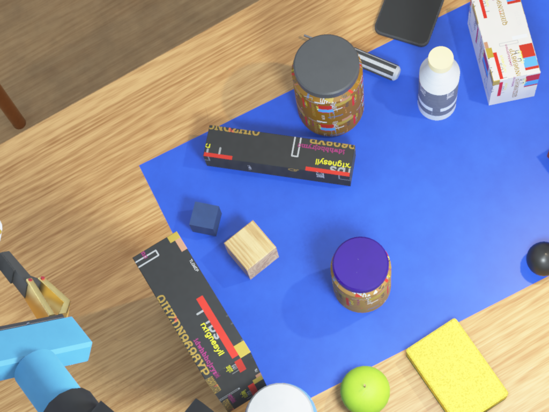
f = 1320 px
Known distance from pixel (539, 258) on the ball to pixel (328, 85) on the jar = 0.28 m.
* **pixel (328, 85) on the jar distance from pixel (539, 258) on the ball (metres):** 0.28
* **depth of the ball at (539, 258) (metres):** 1.36
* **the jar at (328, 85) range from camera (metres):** 1.35
